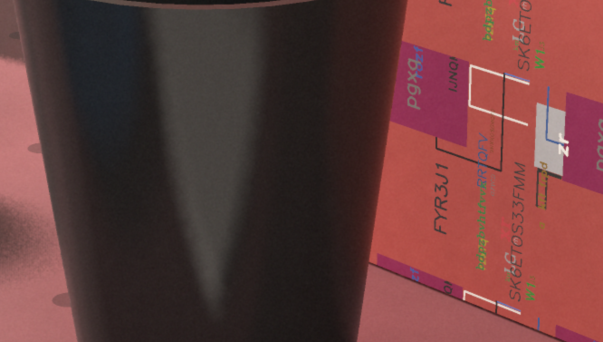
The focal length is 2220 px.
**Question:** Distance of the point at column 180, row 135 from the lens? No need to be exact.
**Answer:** ~18 inches.

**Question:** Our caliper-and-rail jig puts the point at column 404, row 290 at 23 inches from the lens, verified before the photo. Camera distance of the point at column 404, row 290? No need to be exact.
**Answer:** 23 inches.

